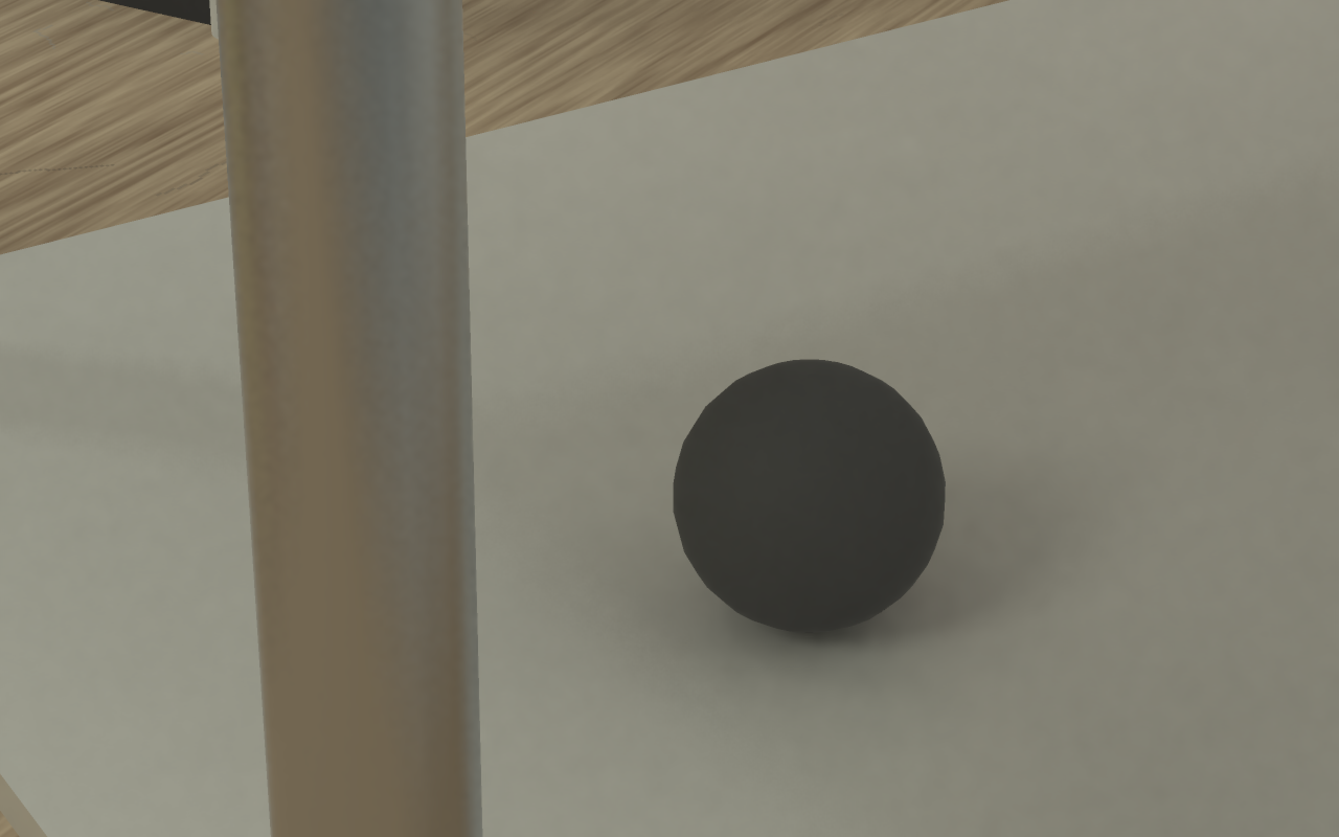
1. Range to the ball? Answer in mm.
451 millimetres
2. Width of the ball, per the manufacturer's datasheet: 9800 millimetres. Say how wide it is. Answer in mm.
About 39 millimetres, going by the photo. Is 9800 millimetres a typo?
